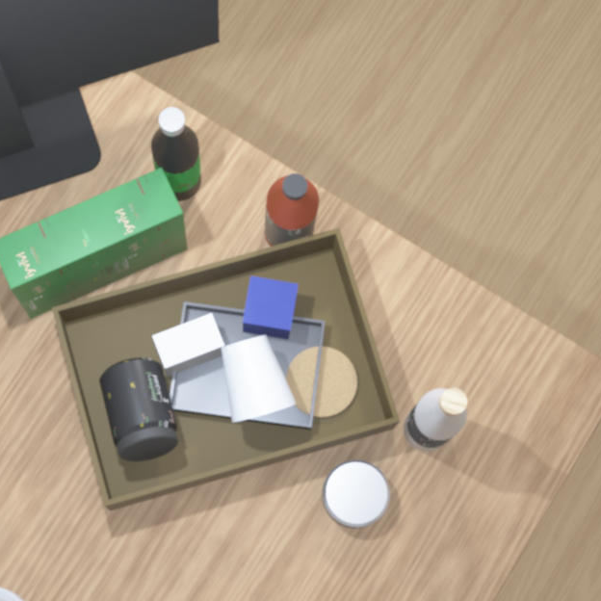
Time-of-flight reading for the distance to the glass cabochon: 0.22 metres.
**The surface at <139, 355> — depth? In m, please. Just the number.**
1.82

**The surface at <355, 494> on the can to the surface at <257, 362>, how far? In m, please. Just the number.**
0.21

